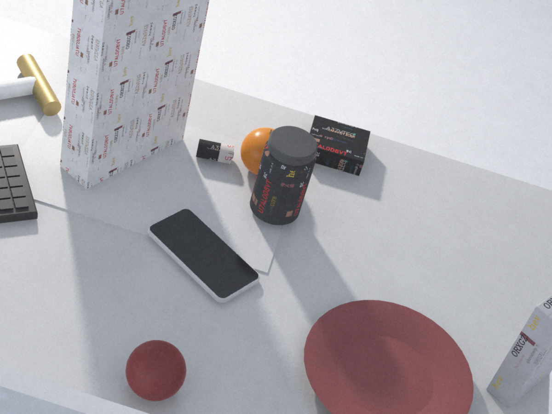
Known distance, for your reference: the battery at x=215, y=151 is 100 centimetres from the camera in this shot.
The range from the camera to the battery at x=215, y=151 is 100 centimetres.
